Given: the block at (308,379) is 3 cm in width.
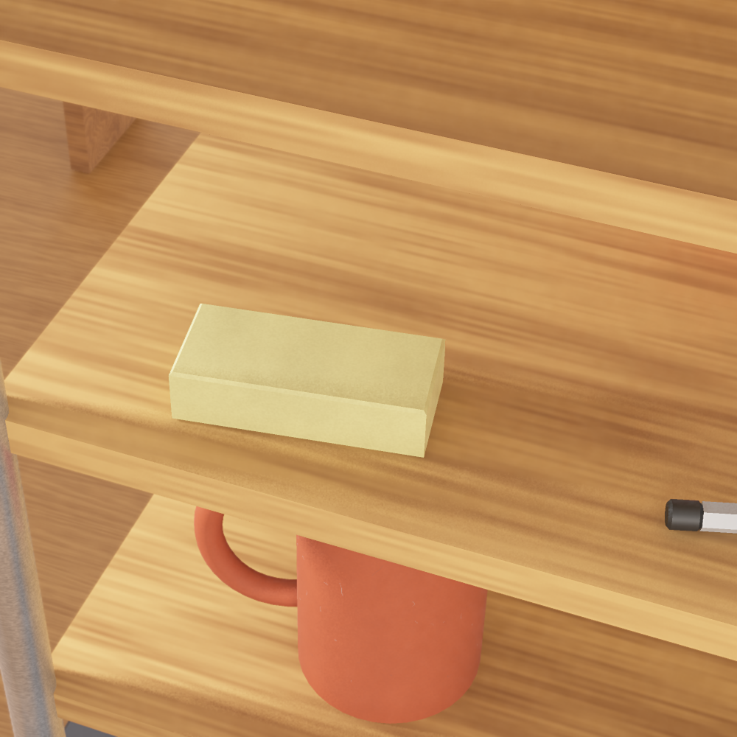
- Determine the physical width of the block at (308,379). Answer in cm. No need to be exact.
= 3
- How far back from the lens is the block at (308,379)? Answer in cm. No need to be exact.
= 38
